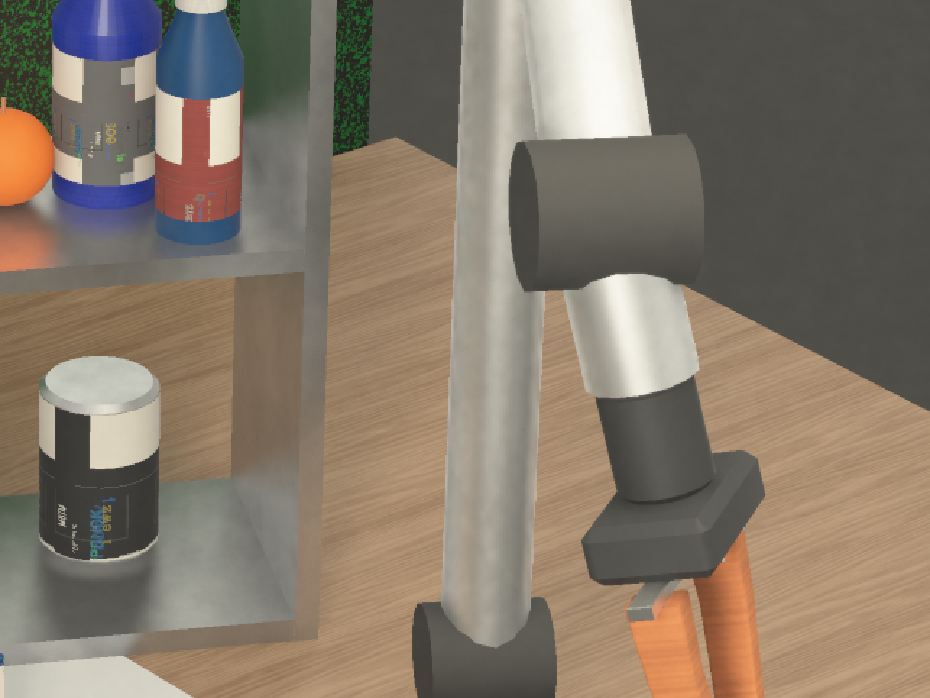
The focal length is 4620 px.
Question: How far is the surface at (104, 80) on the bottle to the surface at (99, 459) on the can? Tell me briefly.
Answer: approx 0.8 ft

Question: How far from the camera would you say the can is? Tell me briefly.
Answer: Maybe 9.2 ft.

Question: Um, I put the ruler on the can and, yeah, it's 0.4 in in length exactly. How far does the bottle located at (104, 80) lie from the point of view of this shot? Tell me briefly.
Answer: Close to 8.8 ft.

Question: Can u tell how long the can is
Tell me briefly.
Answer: I think there's been a mix-up: it looks like 0.4 ft, not 0.4 in.

